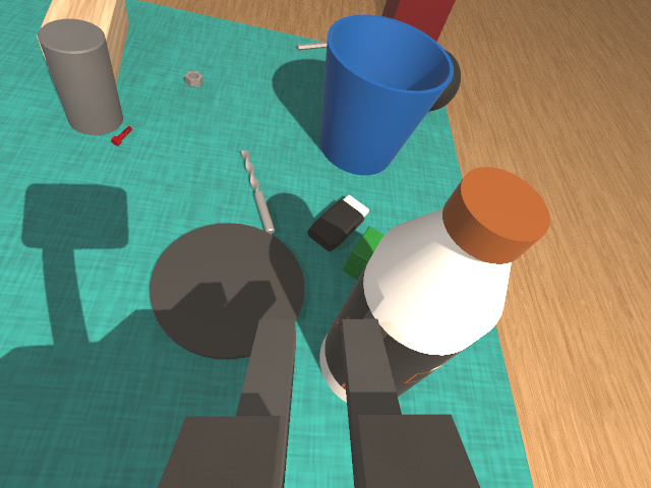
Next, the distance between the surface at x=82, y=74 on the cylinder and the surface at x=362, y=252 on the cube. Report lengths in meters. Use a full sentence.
A straight line from the surface at x=82, y=74 on the cylinder to the surface at x=362, y=252 on the cube would be 0.213 metres long.
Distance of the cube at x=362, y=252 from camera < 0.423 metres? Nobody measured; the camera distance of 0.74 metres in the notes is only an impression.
Yes.
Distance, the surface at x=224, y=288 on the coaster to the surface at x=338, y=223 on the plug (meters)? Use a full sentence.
Measured point to point, the surface at x=224, y=288 on the coaster and the surface at x=338, y=223 on the plug are 0.093 metres apart.
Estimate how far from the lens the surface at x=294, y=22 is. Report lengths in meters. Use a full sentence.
The camera is separated from the surface at x=294, y=22 by 2.21 metres.
